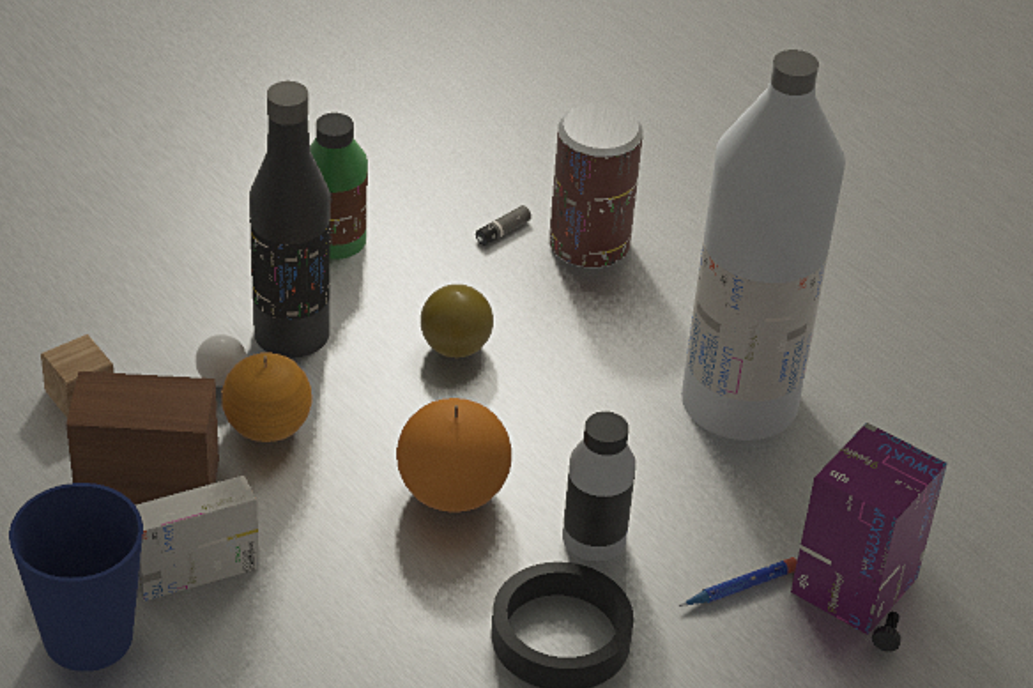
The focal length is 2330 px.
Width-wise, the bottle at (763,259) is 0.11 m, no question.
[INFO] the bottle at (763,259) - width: 0.11 m
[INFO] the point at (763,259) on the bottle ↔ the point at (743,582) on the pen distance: 0.29 m
